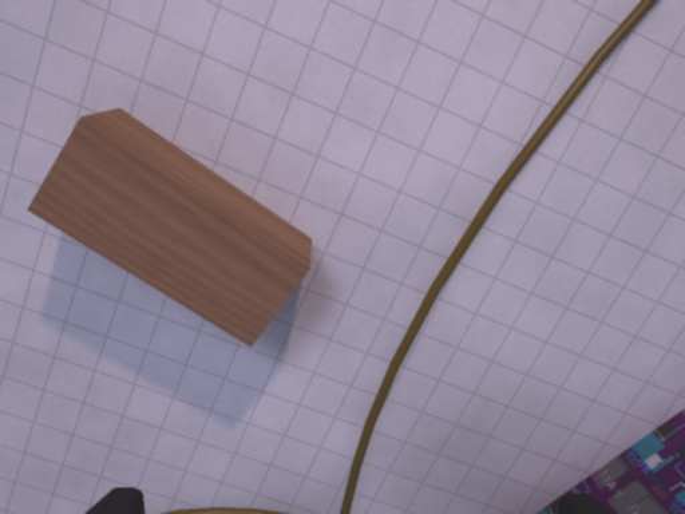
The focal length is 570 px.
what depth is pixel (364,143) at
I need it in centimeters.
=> Relative to the camera, pixel (364,143) sits at a depth of 19.1 centimeters.
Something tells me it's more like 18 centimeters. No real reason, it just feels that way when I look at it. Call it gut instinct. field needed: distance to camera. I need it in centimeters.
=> The range from the camera to pixel (364,143) is 19.1 centimeters.
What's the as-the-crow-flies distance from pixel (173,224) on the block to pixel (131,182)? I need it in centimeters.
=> The straight-line distance between pixel (173,224) on the block and pixel (131,182) is 1.6 centimeters.
